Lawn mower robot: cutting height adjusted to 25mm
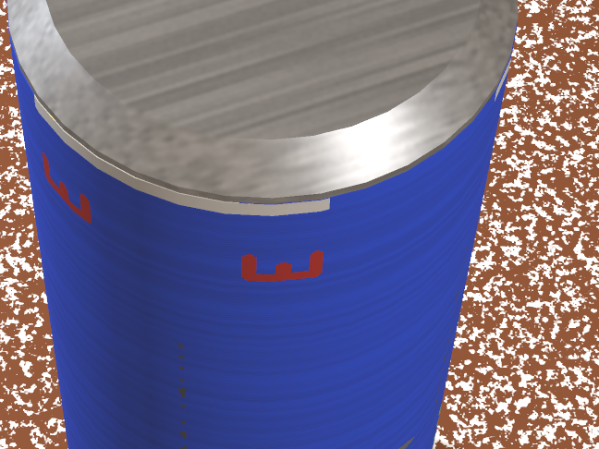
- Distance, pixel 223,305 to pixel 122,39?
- 31mm
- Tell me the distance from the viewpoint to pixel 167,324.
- 205mm
